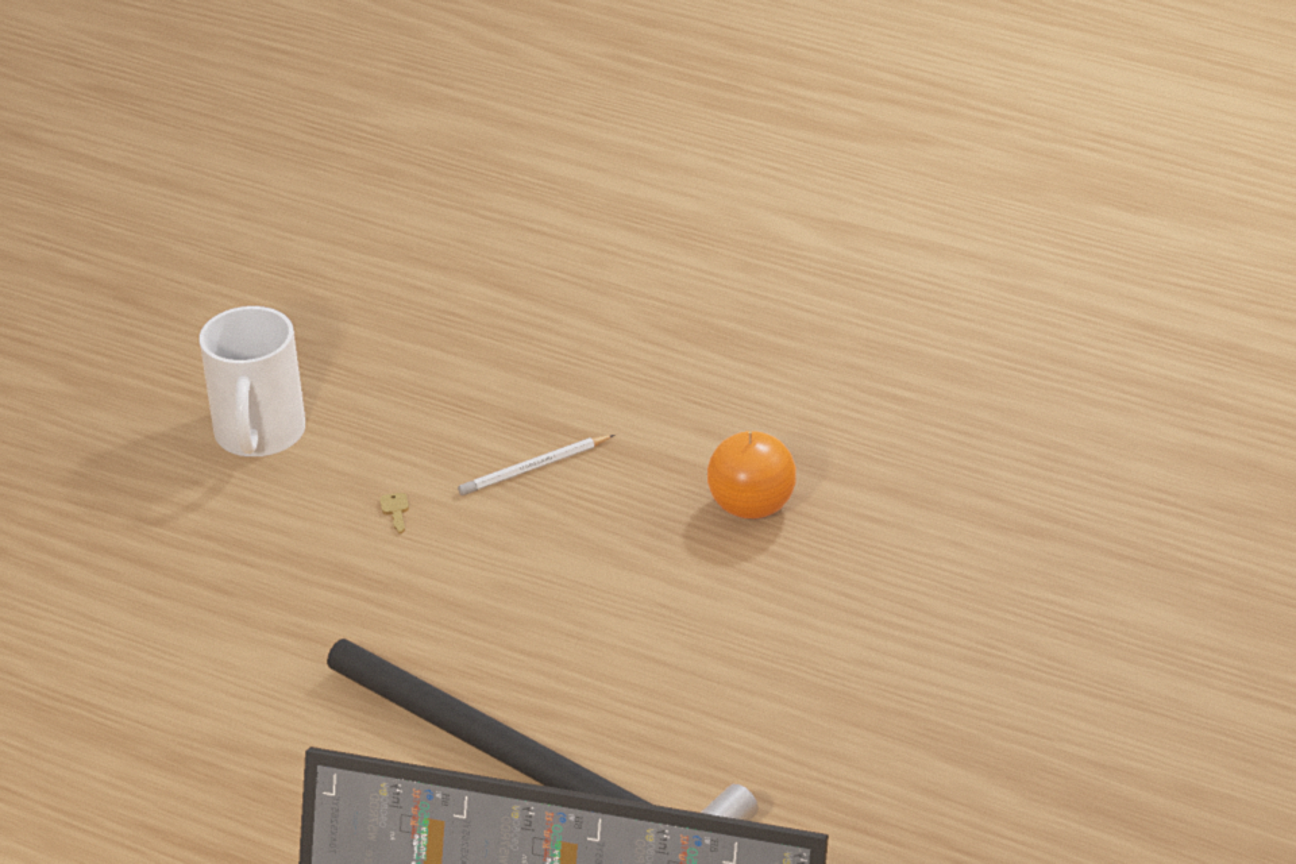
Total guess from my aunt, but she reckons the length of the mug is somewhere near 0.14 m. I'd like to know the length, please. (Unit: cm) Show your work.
Distance from the camera ≈ 280.8 cm
Edge pixels: (242, 308), (263, 455)
Size in pixels = √((263 - 242)² + (455 - 308)²) = 148 px
Focal length ≈ 3610 px
Real size = distance from the camera · size in pixels / focal length = 280.8 · 148 / 3610 = 11.5 cm
